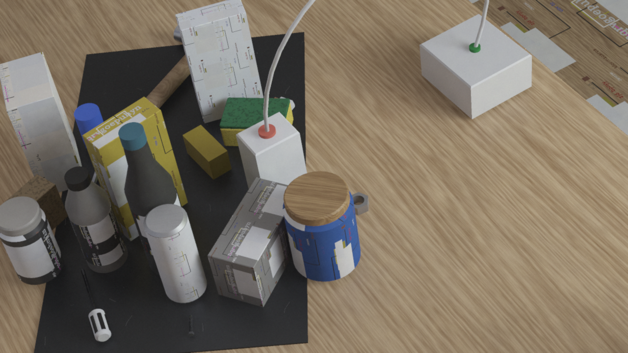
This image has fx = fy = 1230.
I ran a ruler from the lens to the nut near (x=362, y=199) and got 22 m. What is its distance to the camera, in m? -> 22 m can't be right. It looks like about 1.61 m.
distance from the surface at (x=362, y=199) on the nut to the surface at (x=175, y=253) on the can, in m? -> ~0.28 m
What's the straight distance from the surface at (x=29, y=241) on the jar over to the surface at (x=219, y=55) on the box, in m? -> It comes to 0.37 m.
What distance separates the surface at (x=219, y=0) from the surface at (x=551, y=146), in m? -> 0.61 m
